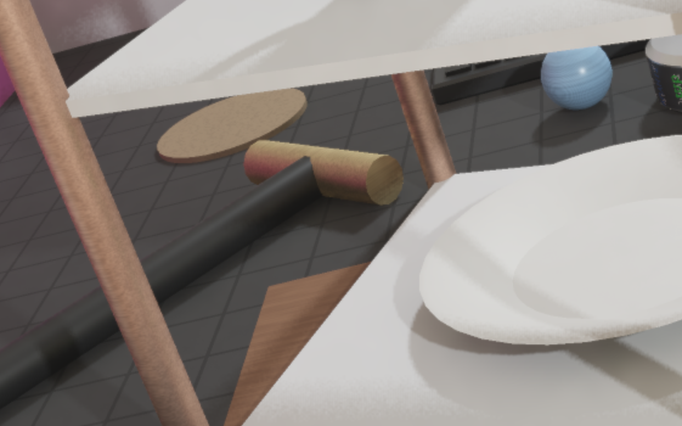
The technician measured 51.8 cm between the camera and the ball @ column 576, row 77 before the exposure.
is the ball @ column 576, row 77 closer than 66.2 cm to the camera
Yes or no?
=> Yes
